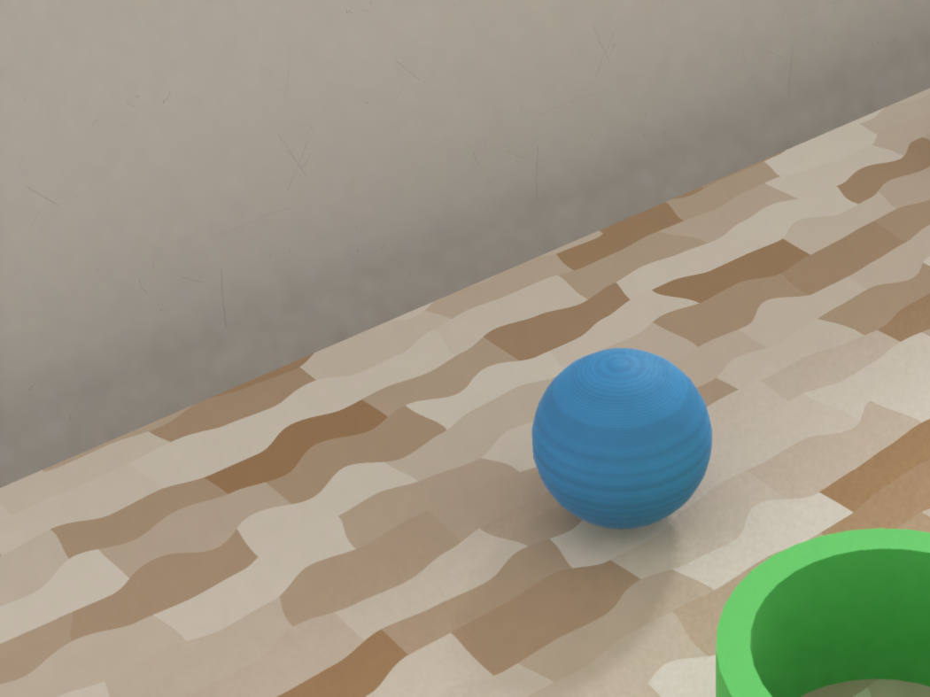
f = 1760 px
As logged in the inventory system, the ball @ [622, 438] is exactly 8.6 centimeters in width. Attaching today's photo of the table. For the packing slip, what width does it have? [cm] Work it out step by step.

Physical size ≈ 8.6 cm (your figure)
Answer: 8.6 cm
